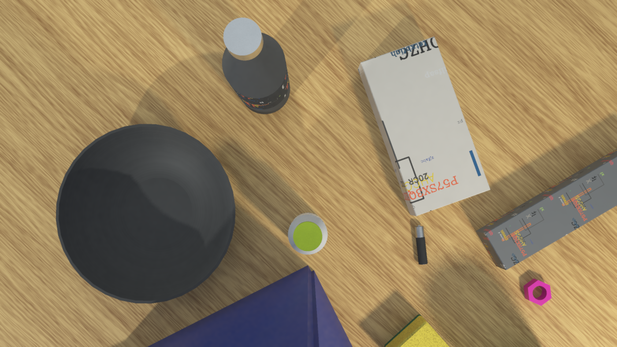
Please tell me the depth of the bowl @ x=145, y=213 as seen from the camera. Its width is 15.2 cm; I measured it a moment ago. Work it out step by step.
Actual size ≈ 15.2 cm (given)
Endpoints: (56, 213), (235, 213)
Size in pixels = 235 − 56 = 179 px
Focal length ≈ 580 px
Distance = focal length × actual size / size in pixels = 580 × 15.2 / 179 = 49.3 cm
